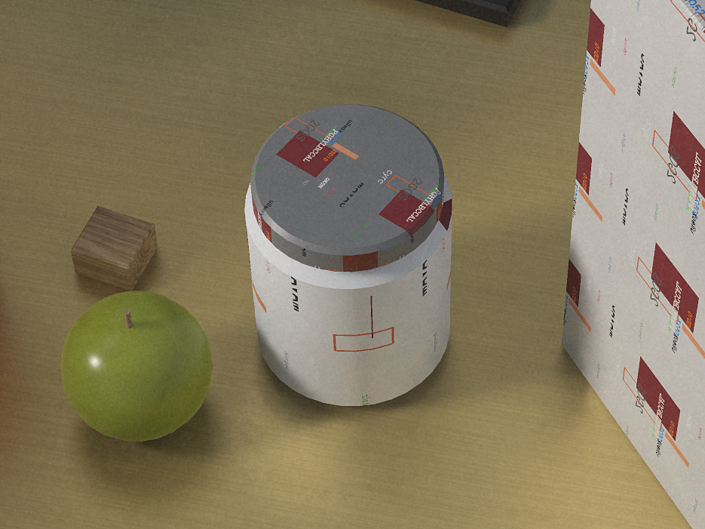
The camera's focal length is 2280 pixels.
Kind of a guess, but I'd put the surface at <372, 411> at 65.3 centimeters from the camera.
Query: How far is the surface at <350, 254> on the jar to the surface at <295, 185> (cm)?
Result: Somewhere around 4.1 centimeters.
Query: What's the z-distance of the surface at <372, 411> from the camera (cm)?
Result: It's roughly 99.4 centimeters from the lens.
